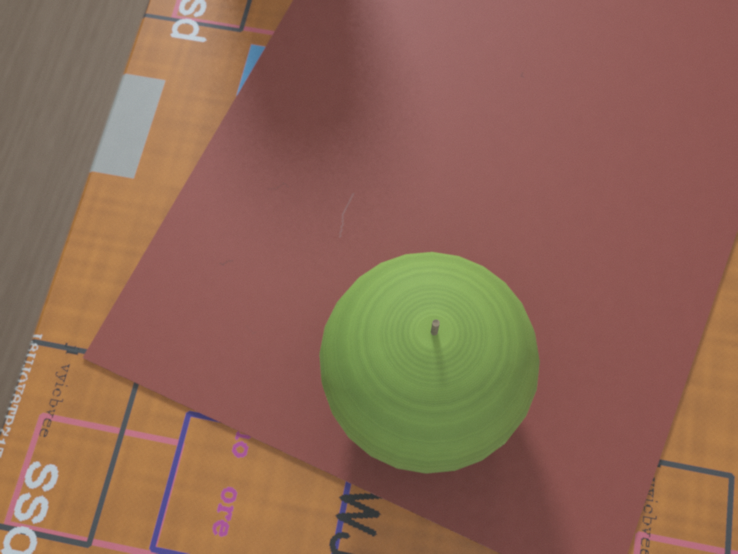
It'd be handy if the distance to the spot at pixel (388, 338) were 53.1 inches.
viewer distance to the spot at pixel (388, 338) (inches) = 11.8
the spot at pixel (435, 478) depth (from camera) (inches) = 14
